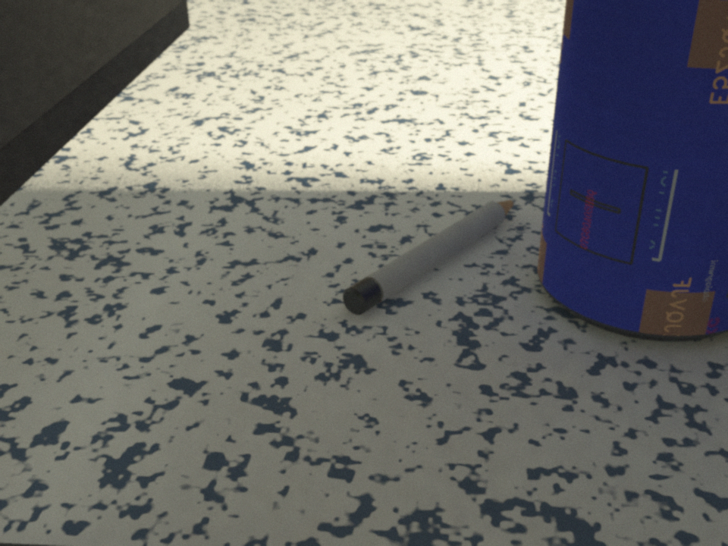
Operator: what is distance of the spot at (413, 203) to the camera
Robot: Around 356mm.
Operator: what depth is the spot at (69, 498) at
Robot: Around 205mm.
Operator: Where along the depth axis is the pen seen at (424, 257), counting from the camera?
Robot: Roughly 295mm from the viewpoint.
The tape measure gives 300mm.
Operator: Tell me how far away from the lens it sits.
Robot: It's 300mm away.
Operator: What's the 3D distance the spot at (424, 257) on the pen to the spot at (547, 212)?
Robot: It comes to 47mm.
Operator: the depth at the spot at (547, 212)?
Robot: It's 280mm away.
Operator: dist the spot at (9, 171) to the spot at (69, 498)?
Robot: Straight line: 83mm.
